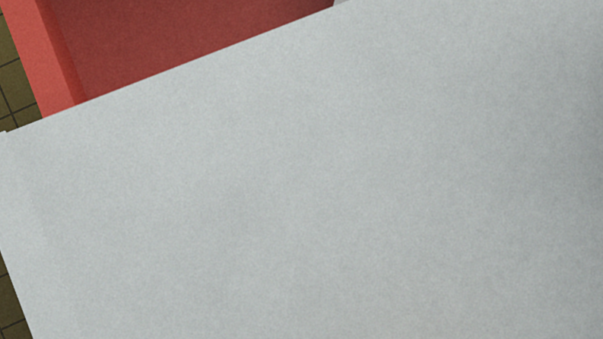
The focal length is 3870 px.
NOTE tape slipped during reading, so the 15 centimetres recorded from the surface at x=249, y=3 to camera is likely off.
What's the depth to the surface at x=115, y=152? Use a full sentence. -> The range from the camera to the surface at x=115, y=152 is 86.7 centimetres.
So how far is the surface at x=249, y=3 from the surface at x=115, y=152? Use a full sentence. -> In the real scene, the surface at x=249, y=3 and the surface at x=115, y=152 are separated by 14.6 centimetres, point to point.
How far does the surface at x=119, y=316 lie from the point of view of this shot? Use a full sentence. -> The depth of the surface at x=119, y=316 is 86.1 centimetres.
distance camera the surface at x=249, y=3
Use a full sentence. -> The camera depth at the surface at x=249, y=3 is 100.4 centimetres.
